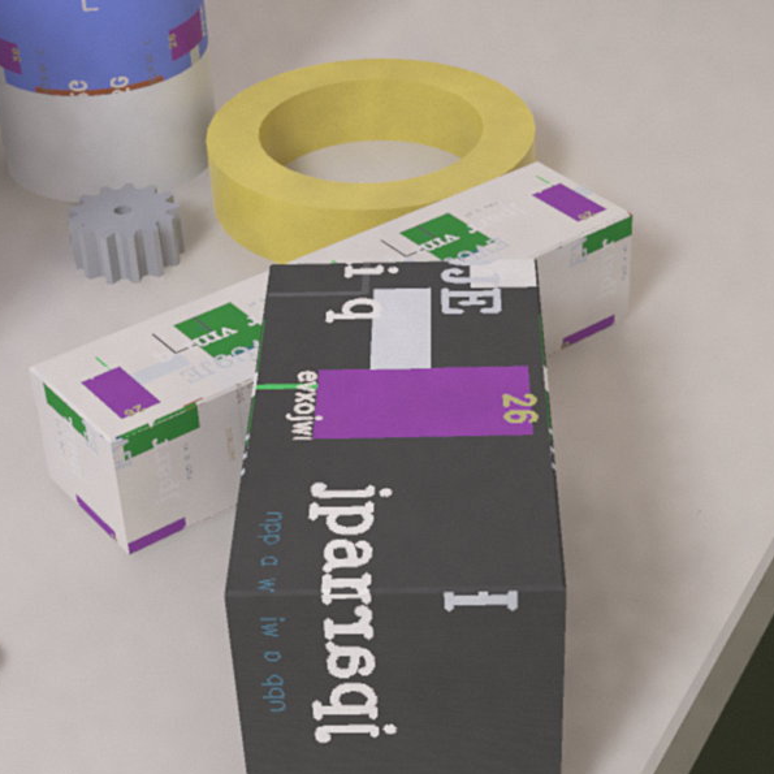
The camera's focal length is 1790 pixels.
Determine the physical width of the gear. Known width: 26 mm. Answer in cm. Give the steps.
Physical span = 2.6 cm, as given
So the width is 2.6 cm.
